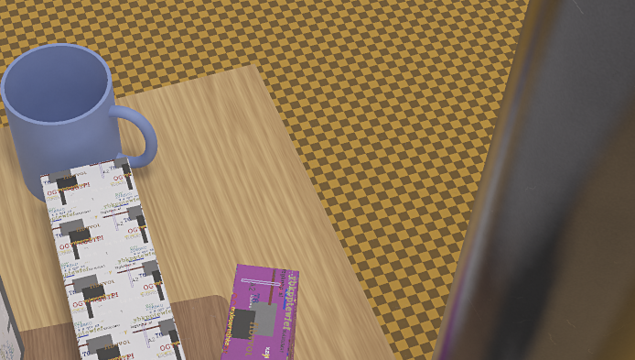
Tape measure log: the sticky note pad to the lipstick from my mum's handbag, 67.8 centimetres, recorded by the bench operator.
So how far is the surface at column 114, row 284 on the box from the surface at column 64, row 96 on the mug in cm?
My estimate is 21.1 centimetres.

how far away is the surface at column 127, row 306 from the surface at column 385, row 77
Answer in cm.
Straight line: 153.9 centimetres.

